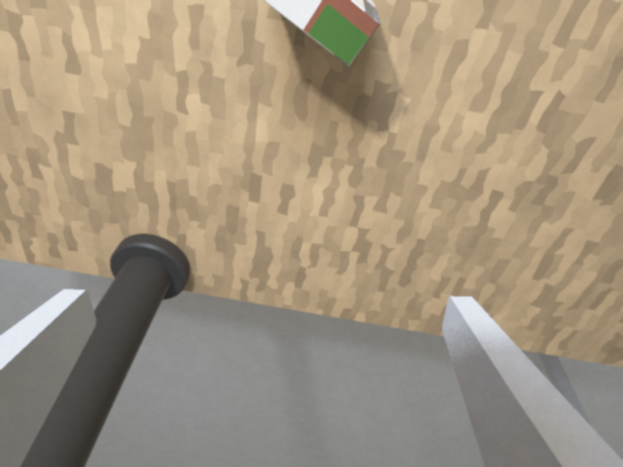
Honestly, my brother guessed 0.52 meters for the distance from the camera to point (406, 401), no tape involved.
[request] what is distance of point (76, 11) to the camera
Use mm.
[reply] Around 357mm
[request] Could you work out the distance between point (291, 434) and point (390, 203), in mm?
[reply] Around 2150mm
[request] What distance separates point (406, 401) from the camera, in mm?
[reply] Around 2037mm
